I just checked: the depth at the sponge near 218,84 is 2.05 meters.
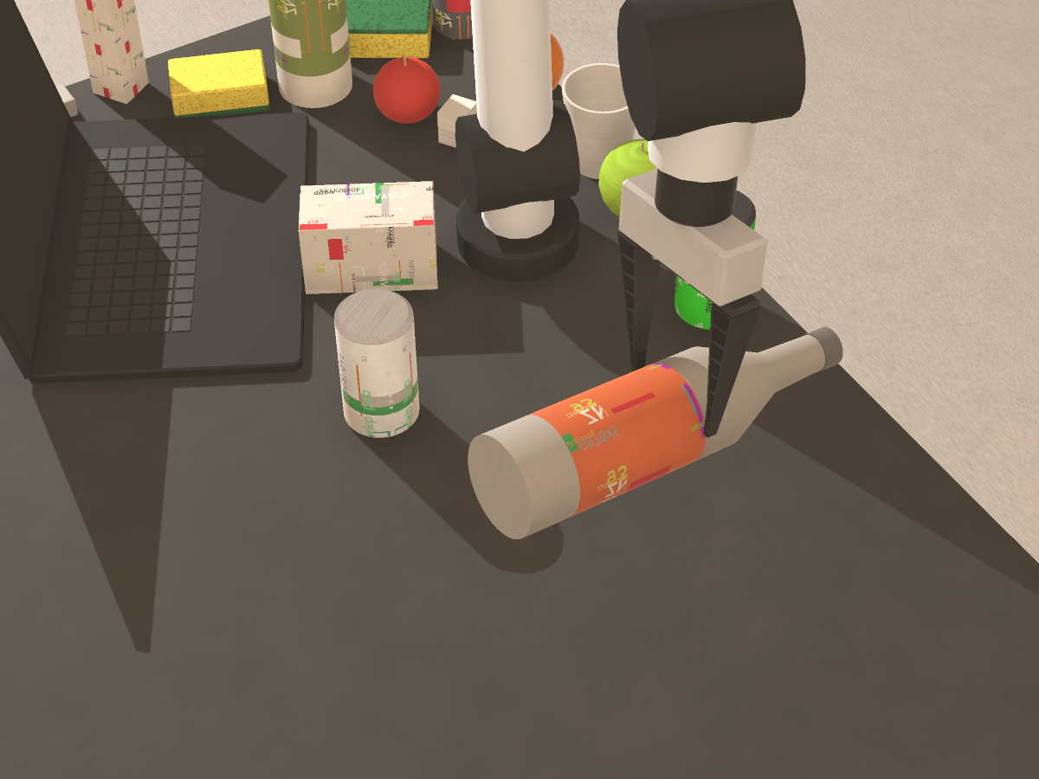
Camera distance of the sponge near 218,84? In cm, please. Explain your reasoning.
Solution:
Depth = 205.0 cm (your figure)
No estimate is needed, so the answer is 205.0 cm.
